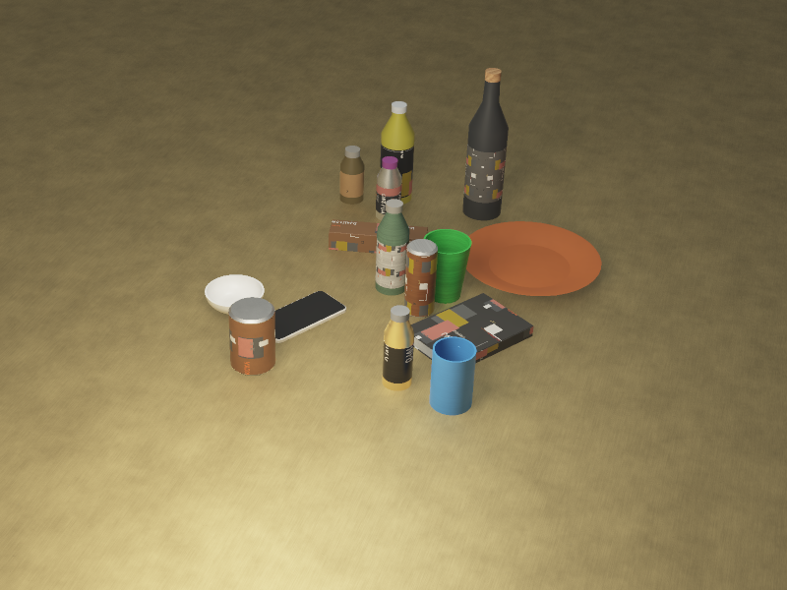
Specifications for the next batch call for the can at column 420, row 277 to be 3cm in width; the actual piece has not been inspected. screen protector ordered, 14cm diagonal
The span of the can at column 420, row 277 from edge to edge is 5cm.
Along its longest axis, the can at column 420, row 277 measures 14cm.
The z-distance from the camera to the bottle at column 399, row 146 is 255cm.
